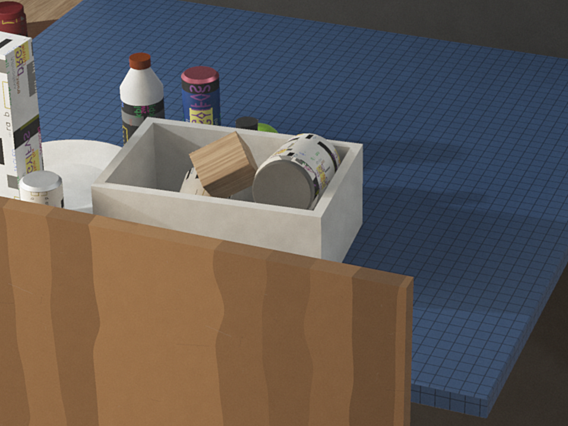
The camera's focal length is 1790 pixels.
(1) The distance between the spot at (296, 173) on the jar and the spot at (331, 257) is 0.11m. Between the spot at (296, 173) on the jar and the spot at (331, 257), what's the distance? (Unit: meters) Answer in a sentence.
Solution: It comes to 0.11m.
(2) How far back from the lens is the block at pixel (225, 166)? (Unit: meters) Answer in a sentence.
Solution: The camera is 2.03m from the block at pixel (225, 166).
